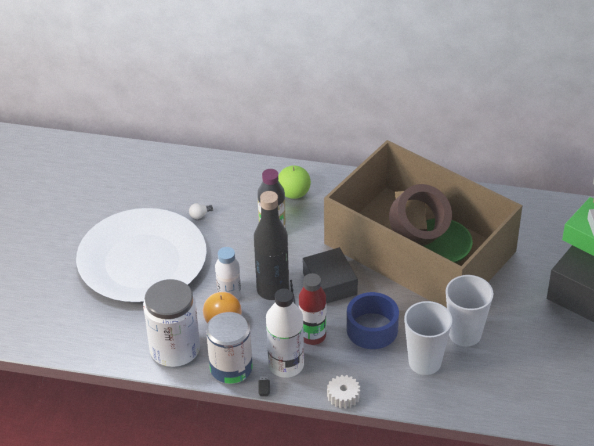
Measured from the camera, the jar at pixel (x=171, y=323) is 2.3 meters away.
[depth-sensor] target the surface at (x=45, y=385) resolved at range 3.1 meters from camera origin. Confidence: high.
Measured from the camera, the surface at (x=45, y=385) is 3.1 meters away.
